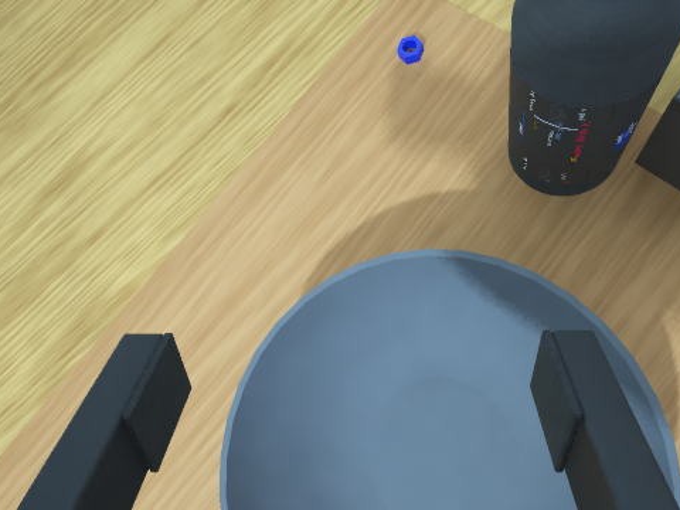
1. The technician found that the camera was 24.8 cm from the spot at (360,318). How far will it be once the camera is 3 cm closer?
That would be 21.8 cm.
